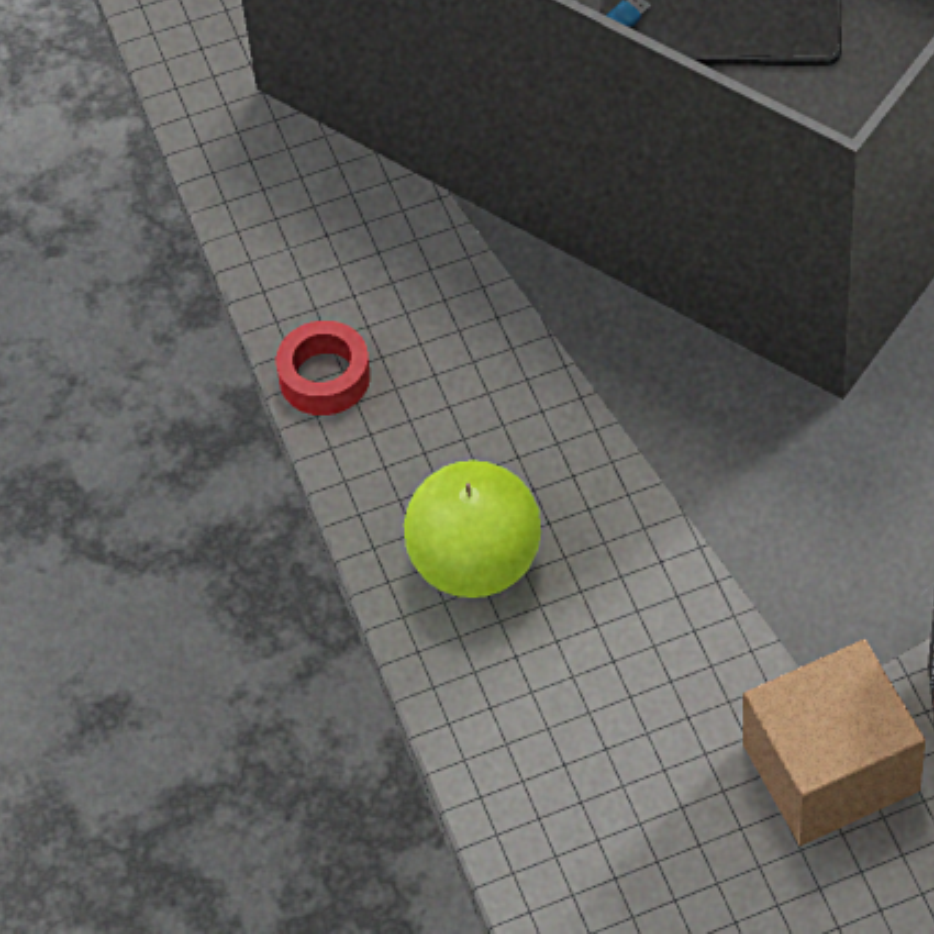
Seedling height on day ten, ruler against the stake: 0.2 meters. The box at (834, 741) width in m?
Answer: About 0.08 meters
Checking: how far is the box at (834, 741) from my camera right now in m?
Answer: About 1.68 meters
